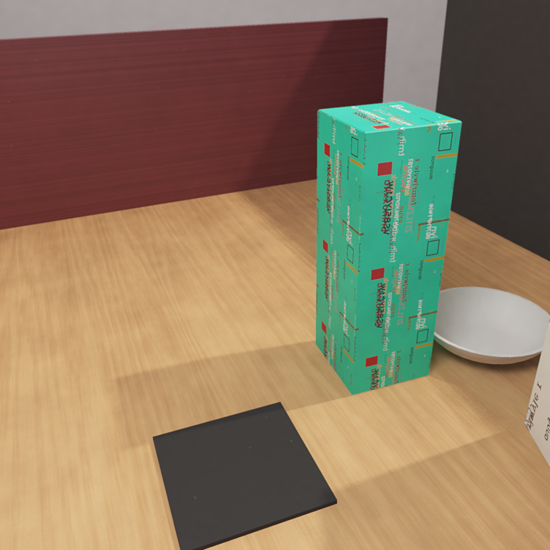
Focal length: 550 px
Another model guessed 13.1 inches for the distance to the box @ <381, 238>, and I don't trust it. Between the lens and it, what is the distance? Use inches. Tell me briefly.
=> The z-distance from the camera to the box @ <381, 238> is 14.6 inches.
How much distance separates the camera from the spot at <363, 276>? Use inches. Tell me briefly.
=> In camera coordinates, the spot at <363, 276> has a depth of 15 inches.
